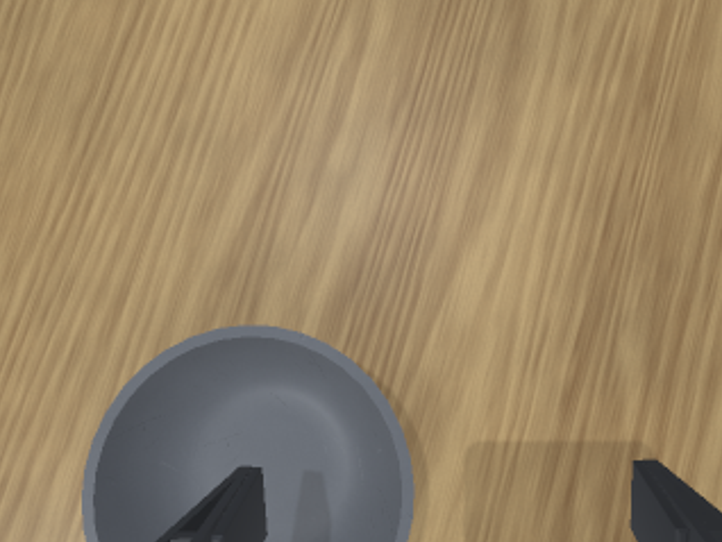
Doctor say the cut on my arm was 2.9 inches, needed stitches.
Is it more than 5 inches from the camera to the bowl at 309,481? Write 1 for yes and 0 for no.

1

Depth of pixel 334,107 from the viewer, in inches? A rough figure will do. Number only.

7

